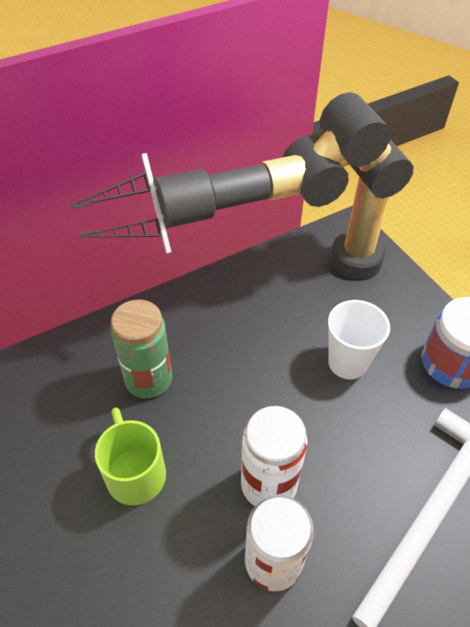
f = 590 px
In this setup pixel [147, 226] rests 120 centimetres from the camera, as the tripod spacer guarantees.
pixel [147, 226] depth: 120 centimetres
